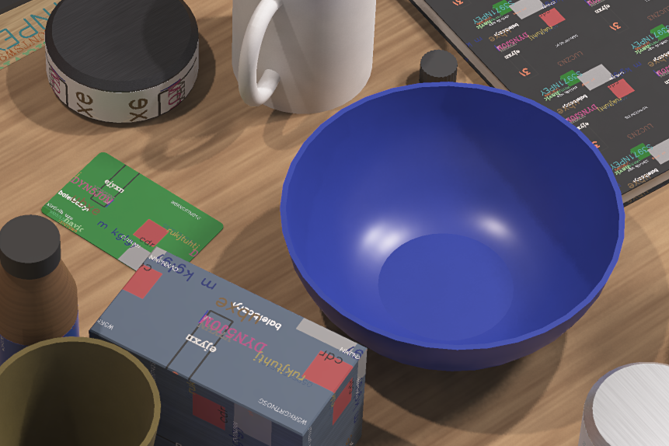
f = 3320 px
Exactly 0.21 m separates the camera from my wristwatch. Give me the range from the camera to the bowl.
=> about 1.79 m
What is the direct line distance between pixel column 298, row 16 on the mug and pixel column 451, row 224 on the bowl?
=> about 0.14 m
